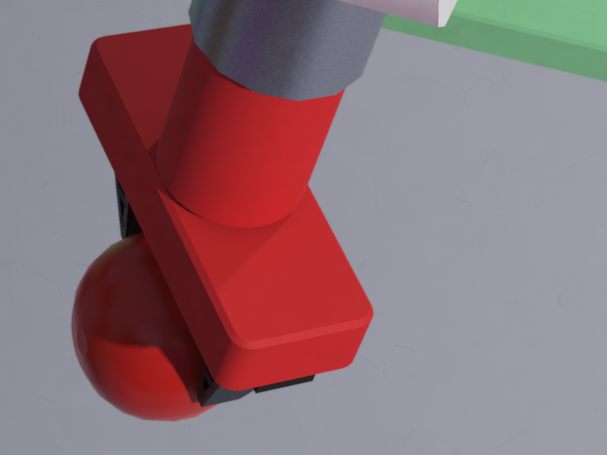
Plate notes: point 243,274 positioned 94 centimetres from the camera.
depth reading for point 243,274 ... 94 centimetres
